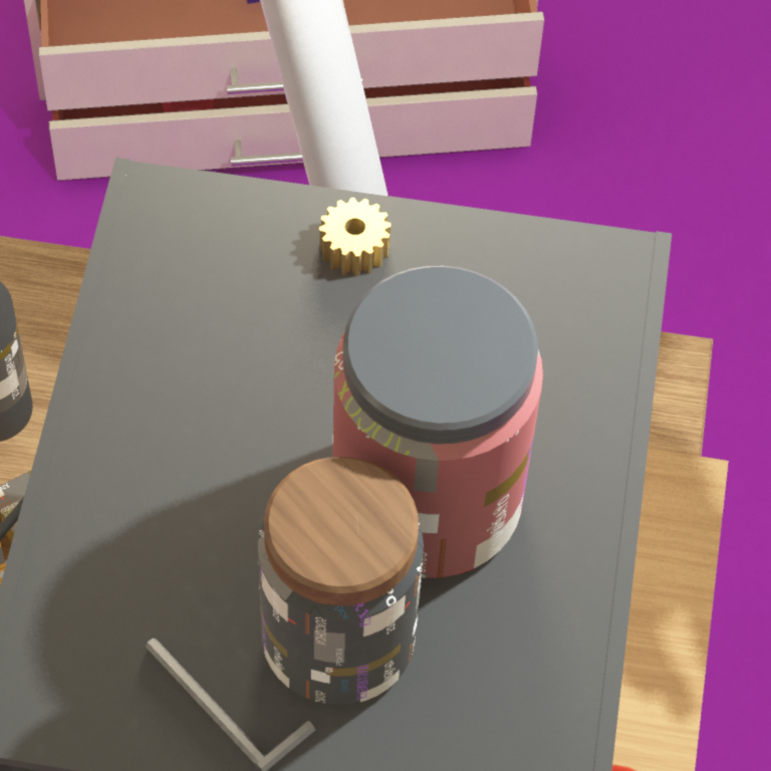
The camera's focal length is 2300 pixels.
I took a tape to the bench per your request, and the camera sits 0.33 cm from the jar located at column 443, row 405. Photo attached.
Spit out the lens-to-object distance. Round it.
Roughly 90 cm. The 0.33 cm figure must have the wrong number or unit.
